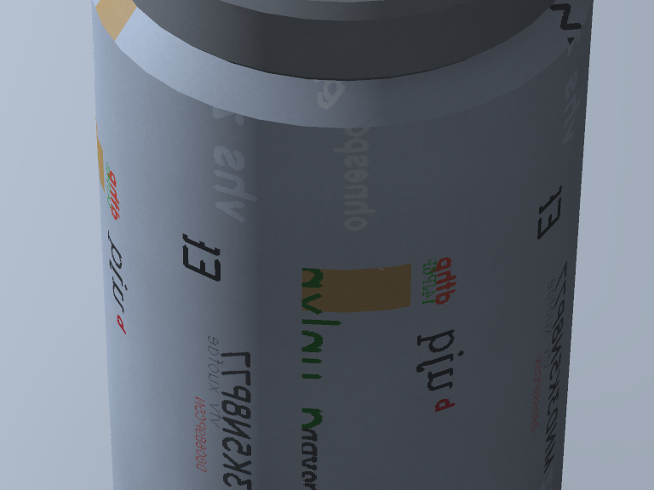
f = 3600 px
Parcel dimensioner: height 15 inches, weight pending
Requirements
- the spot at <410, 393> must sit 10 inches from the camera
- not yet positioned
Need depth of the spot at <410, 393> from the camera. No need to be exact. 23 inches.
